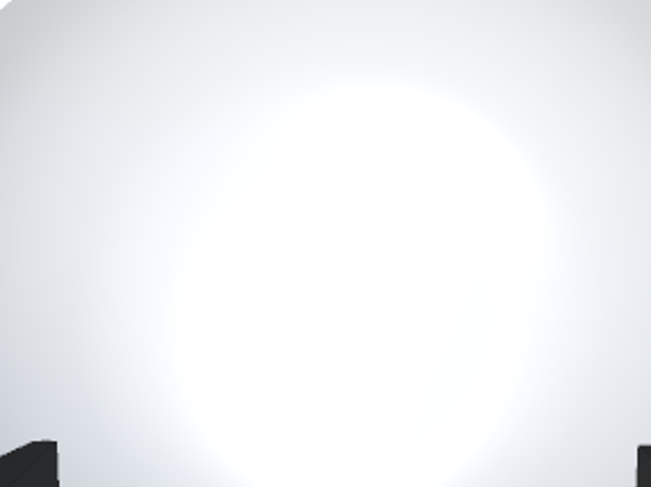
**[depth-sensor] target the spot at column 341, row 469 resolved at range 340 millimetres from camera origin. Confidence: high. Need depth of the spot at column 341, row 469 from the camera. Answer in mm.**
340

